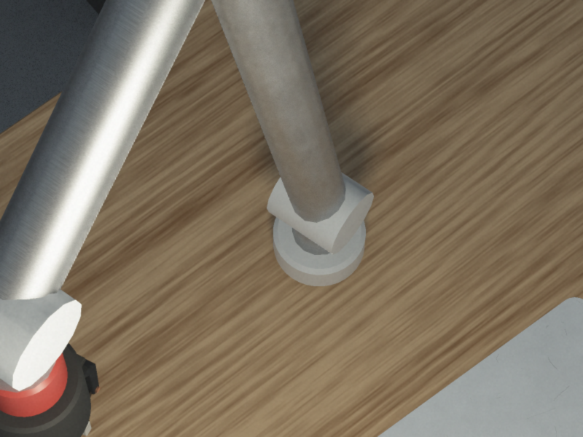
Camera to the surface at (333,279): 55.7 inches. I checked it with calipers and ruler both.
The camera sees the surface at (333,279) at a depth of 55.7 inches.
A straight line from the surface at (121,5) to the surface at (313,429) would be 23.4 inches long.
